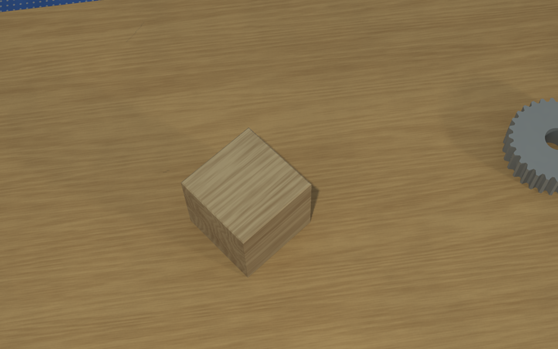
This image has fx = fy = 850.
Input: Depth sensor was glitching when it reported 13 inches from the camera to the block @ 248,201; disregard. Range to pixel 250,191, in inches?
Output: 15.4 inches
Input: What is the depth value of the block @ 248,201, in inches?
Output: 15.3 inches
